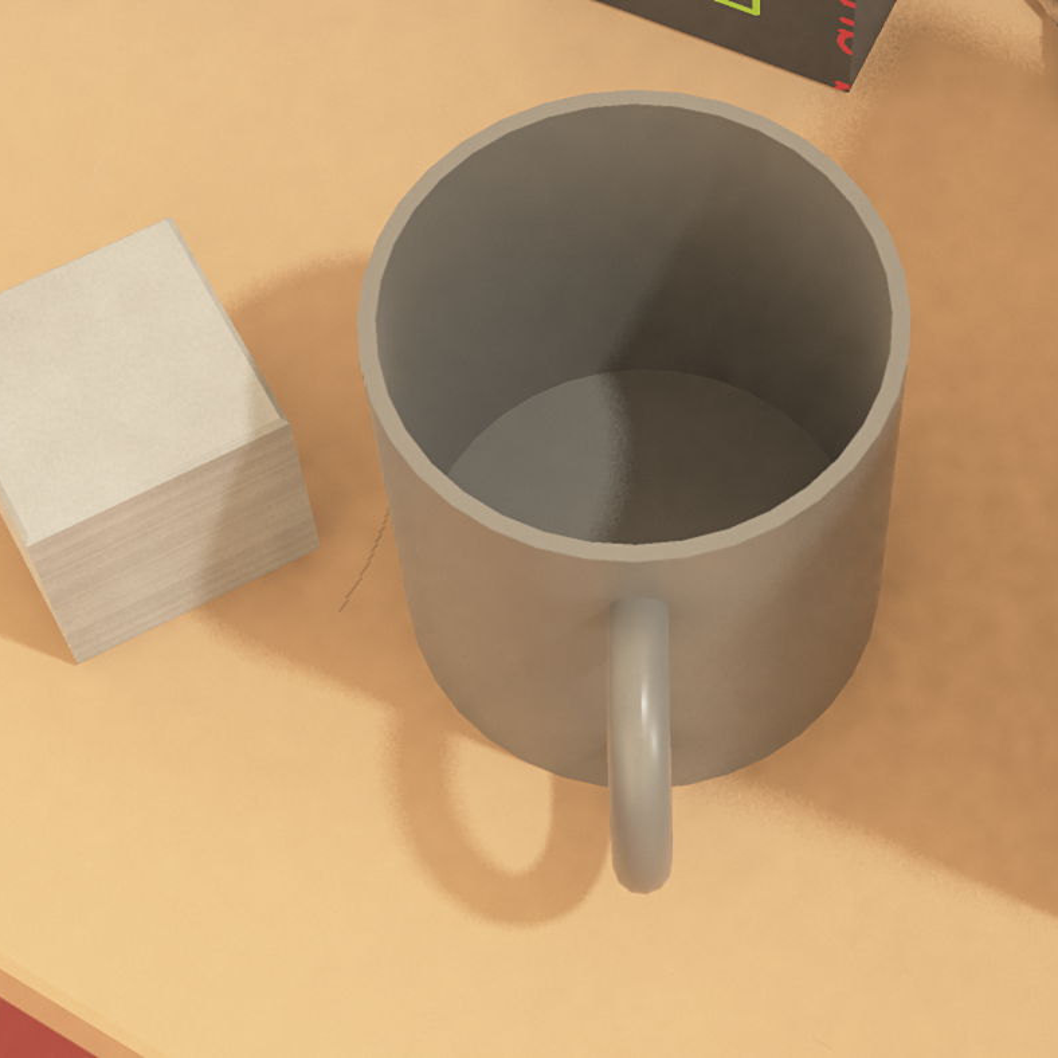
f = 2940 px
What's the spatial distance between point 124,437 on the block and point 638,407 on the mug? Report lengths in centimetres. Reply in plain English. Close to 10.6 cm.
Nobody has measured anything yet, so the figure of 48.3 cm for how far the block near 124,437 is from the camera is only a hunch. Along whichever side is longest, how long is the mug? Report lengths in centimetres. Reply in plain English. Looks like 12.7 cm.
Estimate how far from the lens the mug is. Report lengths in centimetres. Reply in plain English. 57.3 cm from the camera.
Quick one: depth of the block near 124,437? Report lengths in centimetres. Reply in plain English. 51.5 cm.
